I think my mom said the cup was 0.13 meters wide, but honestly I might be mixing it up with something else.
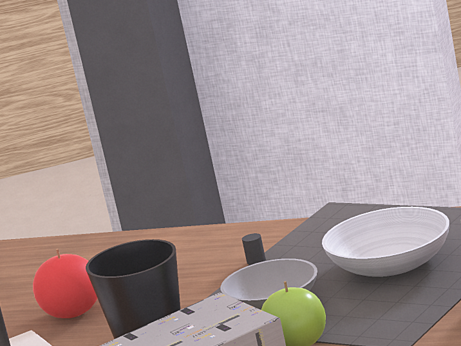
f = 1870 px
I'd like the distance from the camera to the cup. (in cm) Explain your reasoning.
True span ~ 8.3 cm
Opposite edges: (97, 299), (176, 266)
Span in pixels = sqrt((176 - 97)**2 + (299 - 266)**2) = 86 px
Distance = focal length * true span / span in pixels = 1870 * 8.3 / 86 = 180.5 cm
